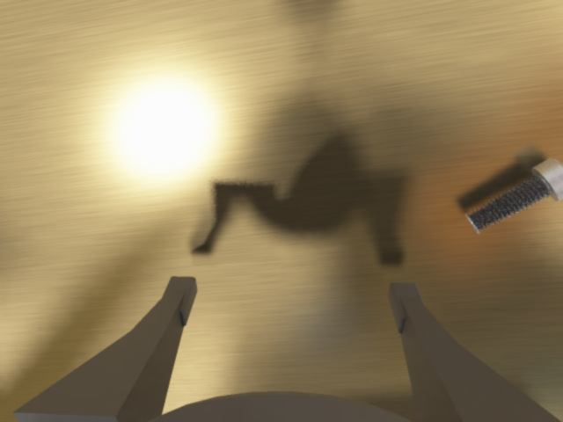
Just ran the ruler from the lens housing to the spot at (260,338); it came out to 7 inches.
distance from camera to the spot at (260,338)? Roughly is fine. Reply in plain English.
The camera is 7 inches from the spot at (260,338).

